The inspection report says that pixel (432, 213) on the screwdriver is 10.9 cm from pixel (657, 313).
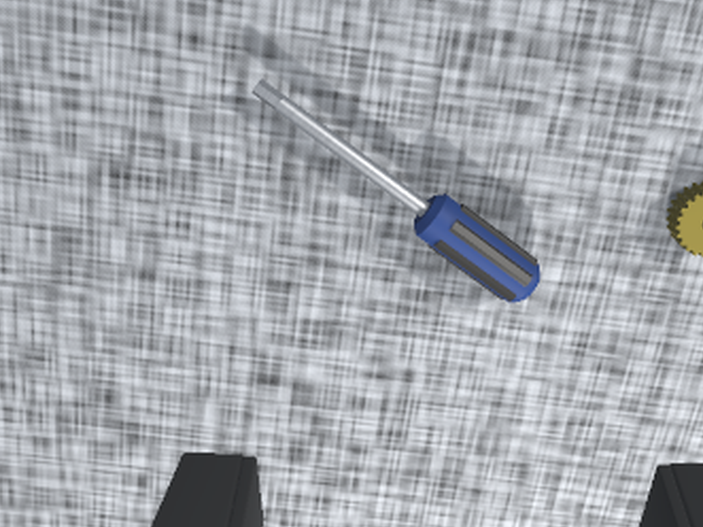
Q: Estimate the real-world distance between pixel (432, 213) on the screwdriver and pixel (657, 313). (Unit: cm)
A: I get 10.9 cm.
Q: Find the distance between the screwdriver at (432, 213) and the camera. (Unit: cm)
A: The depth is 30.9 cm.
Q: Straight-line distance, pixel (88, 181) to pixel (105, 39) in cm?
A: Straight line: 5.4 cm.
